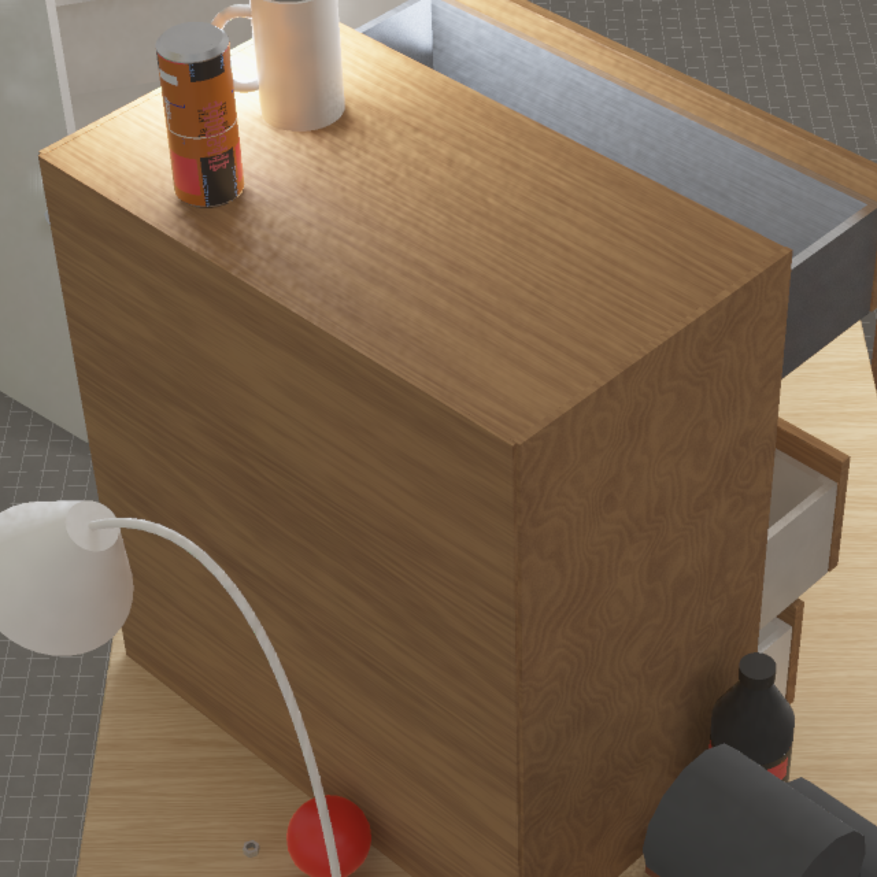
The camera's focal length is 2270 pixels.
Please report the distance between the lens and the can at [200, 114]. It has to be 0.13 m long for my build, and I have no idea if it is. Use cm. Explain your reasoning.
Actual span ≈ 14.0 cm
Endpoints: (189, 22), (212, 207)
Span in pixels = √((212 - 189)² + (207 - 22)²) = 186 px
Depth = focal length × actual span / span in pixels = 2270 × 14.0 / 186 = 170.9 cm
